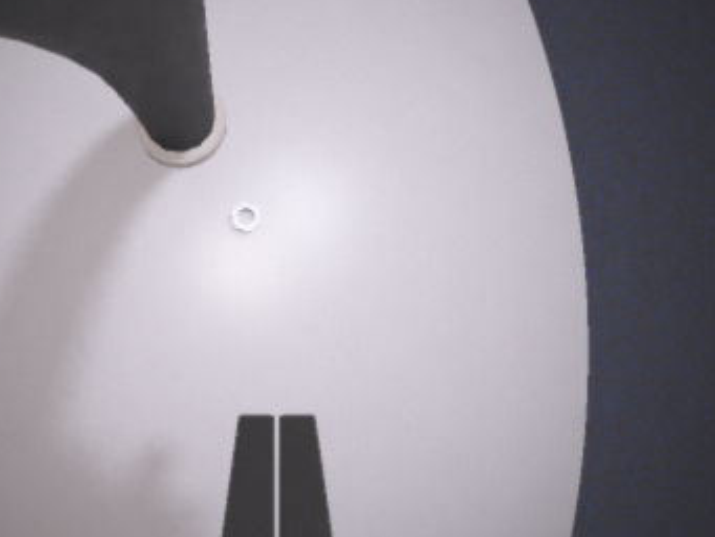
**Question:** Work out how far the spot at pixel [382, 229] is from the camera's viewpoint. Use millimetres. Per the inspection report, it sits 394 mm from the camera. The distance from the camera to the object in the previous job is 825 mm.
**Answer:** 394 mm

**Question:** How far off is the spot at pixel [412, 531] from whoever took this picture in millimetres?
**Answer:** Approx. 393 mm

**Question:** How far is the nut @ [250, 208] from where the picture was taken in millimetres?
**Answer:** Approx. 352 mm

